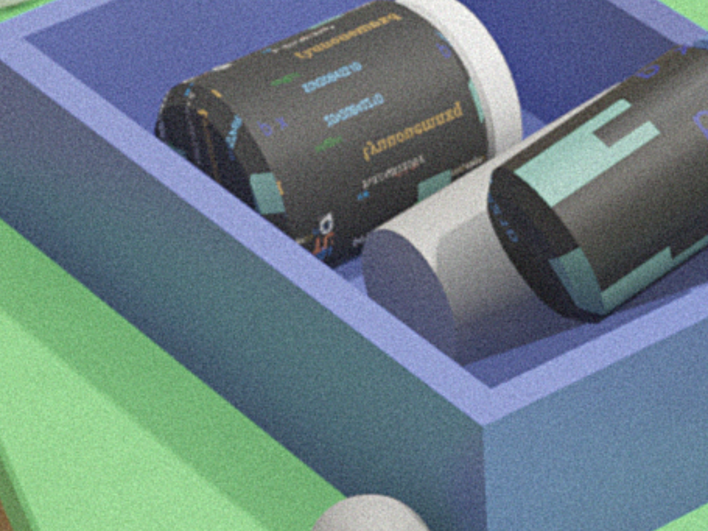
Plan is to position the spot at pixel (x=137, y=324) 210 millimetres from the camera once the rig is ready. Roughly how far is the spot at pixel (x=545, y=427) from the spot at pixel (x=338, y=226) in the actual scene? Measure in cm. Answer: Roughly 16 cm.
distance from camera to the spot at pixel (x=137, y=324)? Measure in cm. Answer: Estimated at 159 cm.
